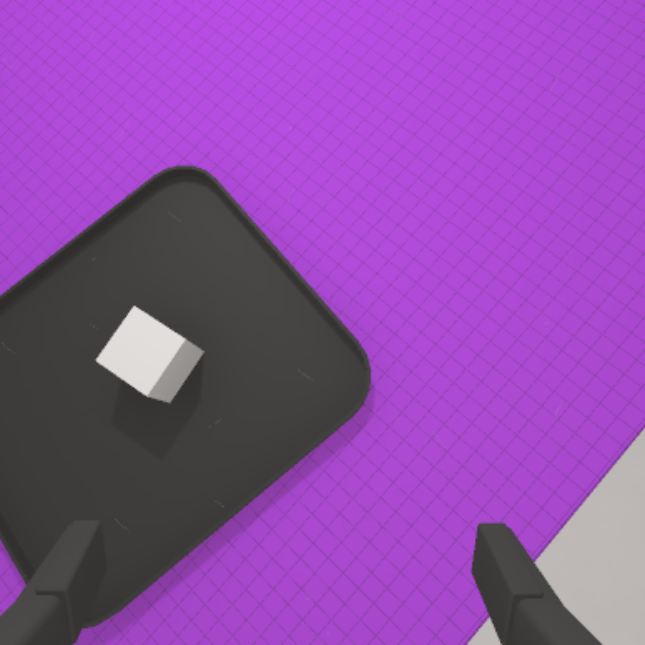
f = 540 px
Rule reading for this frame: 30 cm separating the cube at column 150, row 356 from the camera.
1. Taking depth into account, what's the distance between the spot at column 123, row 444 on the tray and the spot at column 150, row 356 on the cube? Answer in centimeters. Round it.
Approx. 7 cm.
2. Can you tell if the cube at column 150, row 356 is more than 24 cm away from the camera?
Yes.
